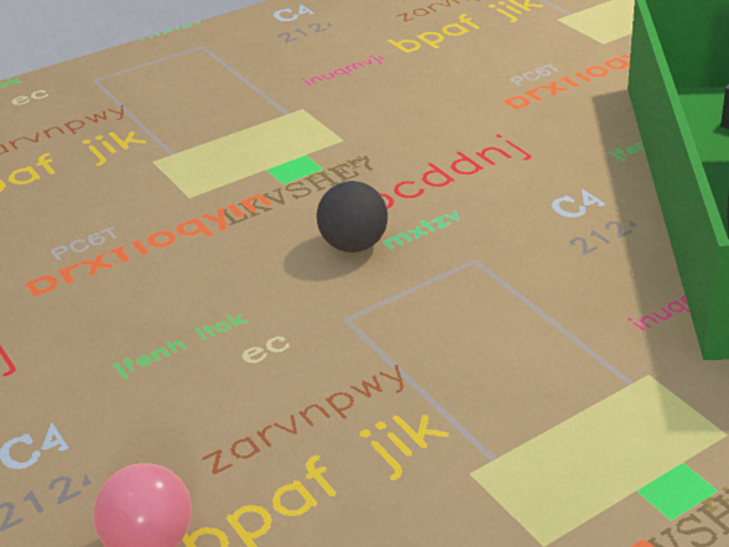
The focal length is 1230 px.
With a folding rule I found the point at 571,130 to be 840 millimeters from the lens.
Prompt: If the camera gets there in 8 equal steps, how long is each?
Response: 105 millimeters

